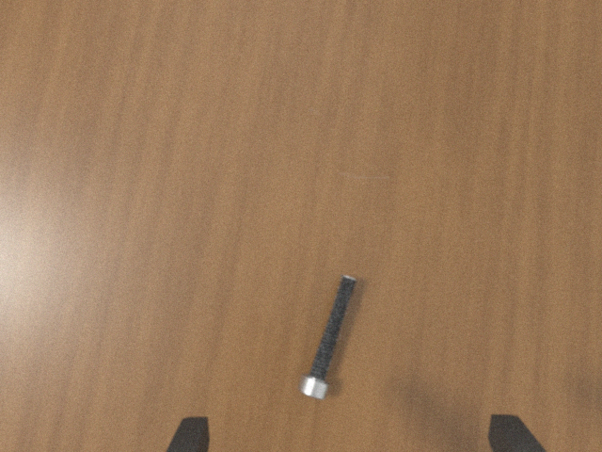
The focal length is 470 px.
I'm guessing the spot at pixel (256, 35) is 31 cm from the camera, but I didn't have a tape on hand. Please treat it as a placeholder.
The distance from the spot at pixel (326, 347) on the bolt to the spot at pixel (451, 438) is 6.7 cm.
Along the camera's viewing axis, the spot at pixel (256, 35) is 21.5 cm out.
